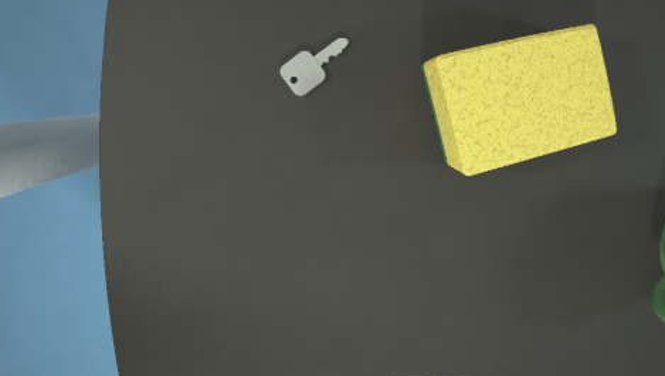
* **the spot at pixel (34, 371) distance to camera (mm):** 1315
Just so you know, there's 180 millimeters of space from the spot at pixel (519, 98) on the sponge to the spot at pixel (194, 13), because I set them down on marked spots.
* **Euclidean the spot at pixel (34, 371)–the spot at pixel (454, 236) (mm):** 1739
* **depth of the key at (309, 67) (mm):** 236
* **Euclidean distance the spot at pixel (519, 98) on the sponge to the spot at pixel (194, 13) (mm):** 180
